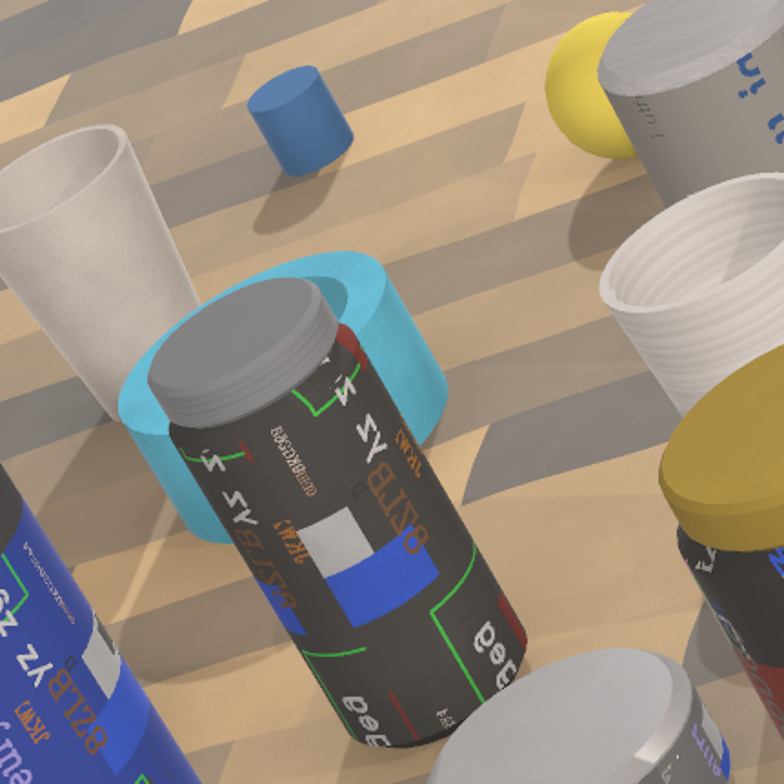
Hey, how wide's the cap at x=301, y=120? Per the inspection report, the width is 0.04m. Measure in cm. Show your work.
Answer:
Actual span = 4.0 cm (as stated)
So the width is 4.0 cm.
